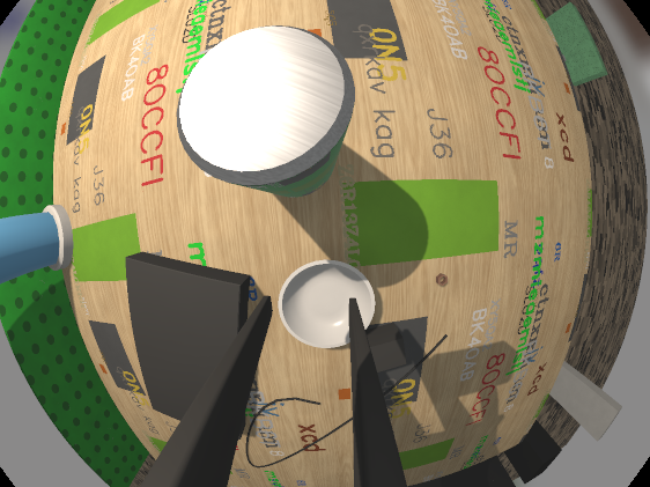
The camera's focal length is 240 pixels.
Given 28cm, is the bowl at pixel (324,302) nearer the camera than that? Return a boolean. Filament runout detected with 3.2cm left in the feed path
True
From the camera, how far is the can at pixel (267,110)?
6.8cm.
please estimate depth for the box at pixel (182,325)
17.8cm.
